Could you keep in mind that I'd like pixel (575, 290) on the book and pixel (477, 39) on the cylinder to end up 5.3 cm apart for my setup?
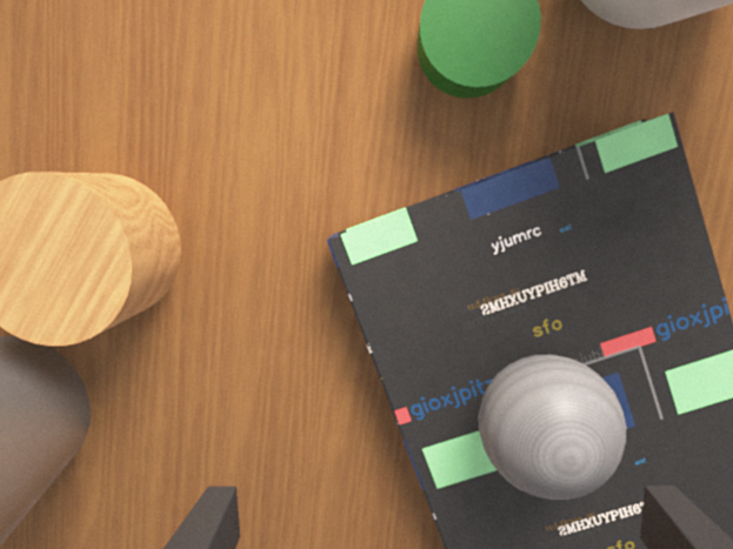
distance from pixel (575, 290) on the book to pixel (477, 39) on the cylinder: 8.7 cm.
